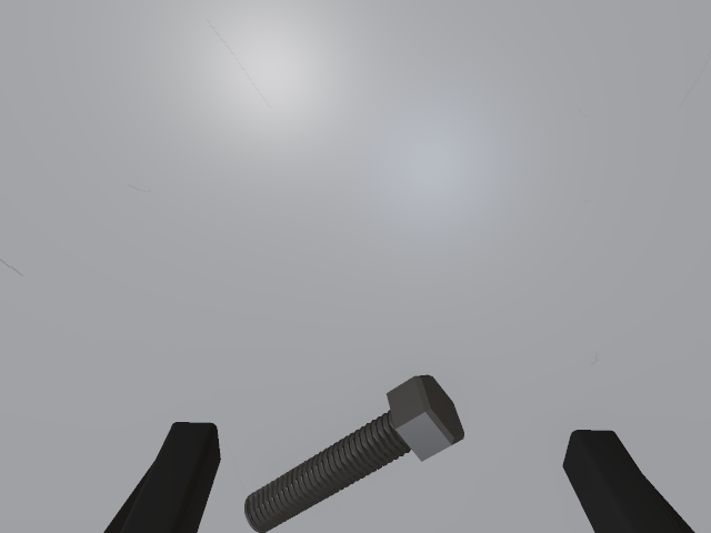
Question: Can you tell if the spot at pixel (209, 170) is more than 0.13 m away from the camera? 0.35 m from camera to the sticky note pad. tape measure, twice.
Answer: No.

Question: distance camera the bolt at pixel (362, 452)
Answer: Around 0.11 m.

